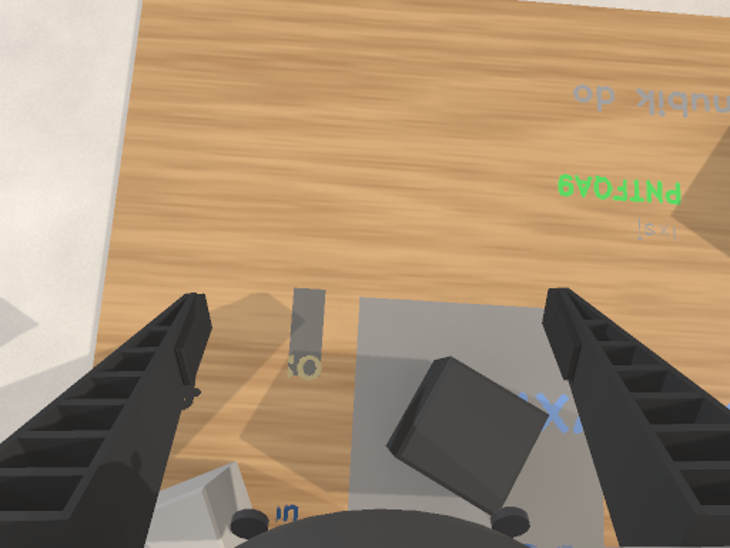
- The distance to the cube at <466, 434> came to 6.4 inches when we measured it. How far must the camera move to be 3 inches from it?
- 3.4 inches.
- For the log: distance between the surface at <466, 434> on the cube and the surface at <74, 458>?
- Approx. 3.9 inches.
